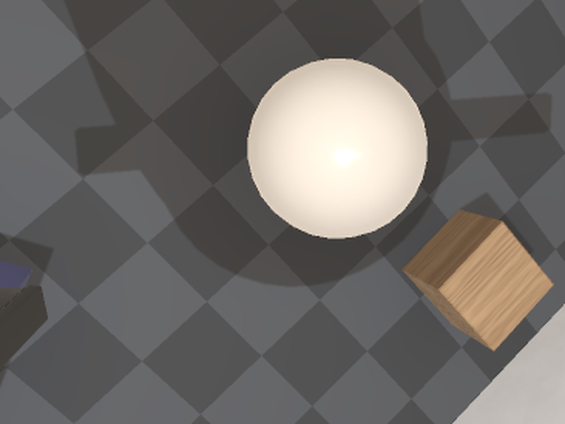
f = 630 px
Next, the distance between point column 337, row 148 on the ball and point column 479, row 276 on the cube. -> approximately 77 mm
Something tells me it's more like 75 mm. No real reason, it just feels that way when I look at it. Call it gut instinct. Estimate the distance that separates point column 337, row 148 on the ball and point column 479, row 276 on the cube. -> approximately 77 mm
